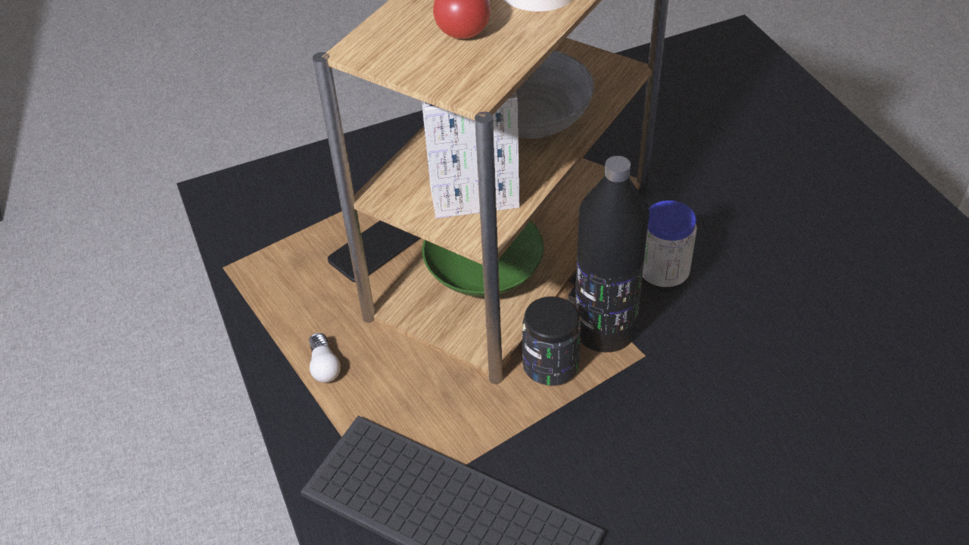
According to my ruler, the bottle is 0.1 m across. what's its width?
0.1 m

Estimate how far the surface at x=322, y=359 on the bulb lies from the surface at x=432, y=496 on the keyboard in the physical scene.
0.3 m

